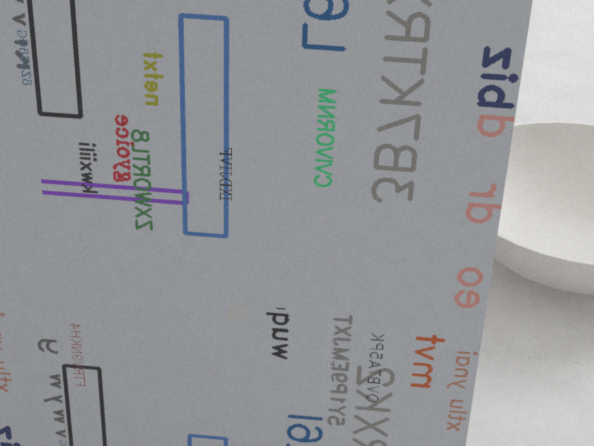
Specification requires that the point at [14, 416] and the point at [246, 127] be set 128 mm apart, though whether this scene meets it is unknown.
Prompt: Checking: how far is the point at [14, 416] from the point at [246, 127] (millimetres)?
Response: Approx. 167 millimetres.

